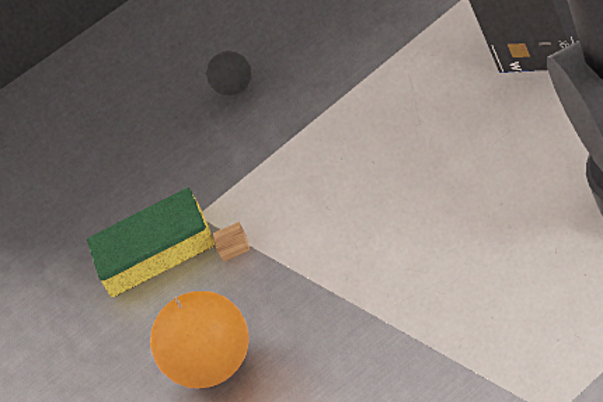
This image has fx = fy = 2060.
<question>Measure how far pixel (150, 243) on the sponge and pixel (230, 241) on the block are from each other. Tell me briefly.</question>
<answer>Roughly 0.07 m.</answer>
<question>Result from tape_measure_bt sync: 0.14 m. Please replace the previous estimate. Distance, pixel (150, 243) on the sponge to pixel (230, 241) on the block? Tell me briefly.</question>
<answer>Straight line: 0.14 m.</answer>
